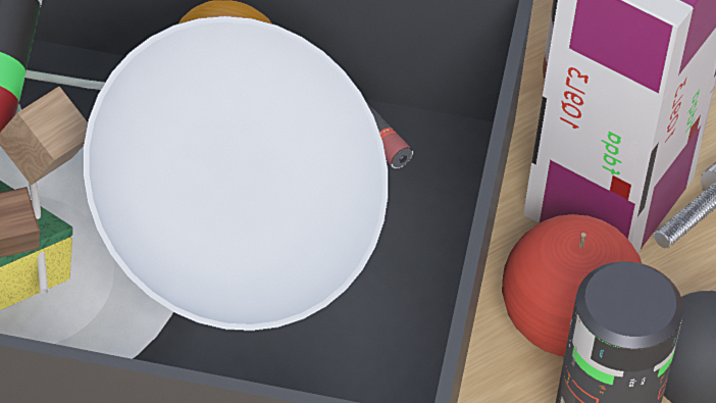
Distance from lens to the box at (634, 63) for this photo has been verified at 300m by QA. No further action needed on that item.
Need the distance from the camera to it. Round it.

That 300m doesn't fit this picture. I'd estimate 1.5m.

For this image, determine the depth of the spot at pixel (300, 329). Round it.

1.6m.

